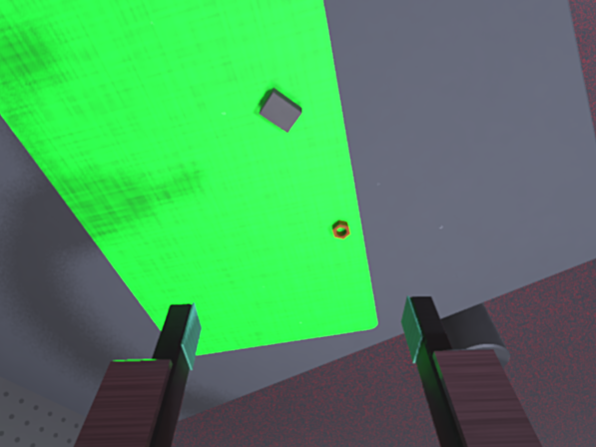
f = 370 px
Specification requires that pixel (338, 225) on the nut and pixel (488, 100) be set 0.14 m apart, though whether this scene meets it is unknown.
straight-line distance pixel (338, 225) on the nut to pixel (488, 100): 0.19 m
